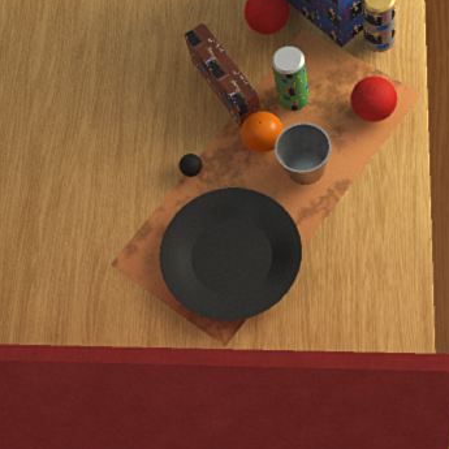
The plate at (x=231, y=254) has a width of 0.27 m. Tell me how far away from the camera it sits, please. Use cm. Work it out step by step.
Actual span ≈ 27.0 cm, as given
Endpoints: (167, 285), (293, 223)
Apparent span = √((293 - 167)² + (285 - 223)²) = 140 px
Focal length ≈ 1150 px
Depth = focal length × actual span / apparent span = 1150 × 27.0 / 140 = 221.8 cm
